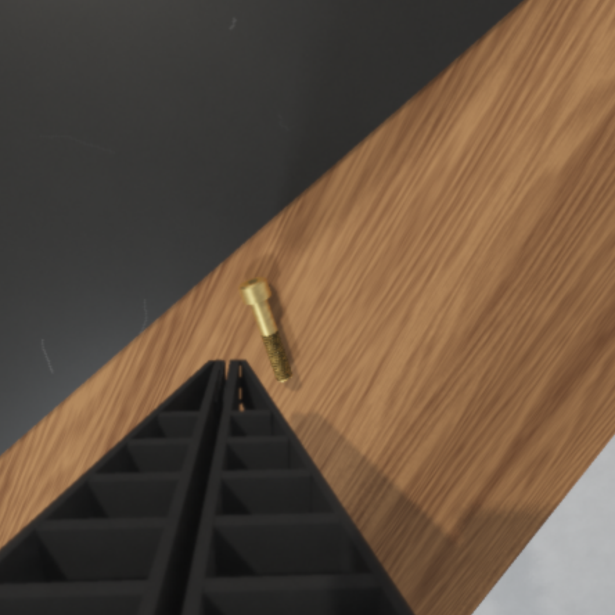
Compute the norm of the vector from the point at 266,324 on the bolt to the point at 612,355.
Around 4.7 inches

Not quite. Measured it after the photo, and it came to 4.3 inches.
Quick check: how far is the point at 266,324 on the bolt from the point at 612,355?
4.3 inches

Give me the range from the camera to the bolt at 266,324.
Around 5 inches

